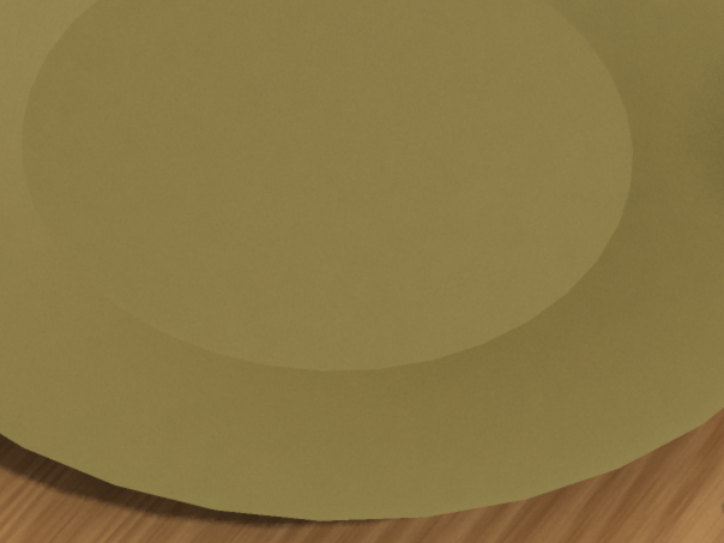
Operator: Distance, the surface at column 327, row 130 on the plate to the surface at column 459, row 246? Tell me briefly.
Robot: They're about 1.4 inches apart.
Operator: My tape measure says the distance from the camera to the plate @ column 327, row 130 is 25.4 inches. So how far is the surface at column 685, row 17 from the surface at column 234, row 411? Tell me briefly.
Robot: Straight line: 4.7 inches.
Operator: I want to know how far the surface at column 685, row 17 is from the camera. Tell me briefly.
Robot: The camera is 25.9 inches from the surface at column 685, row 17.
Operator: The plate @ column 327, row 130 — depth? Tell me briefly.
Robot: The camera is 25.4 inches from the plate @ column 327, row 130.
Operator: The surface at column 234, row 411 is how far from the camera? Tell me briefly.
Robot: That's 23.4 inches.
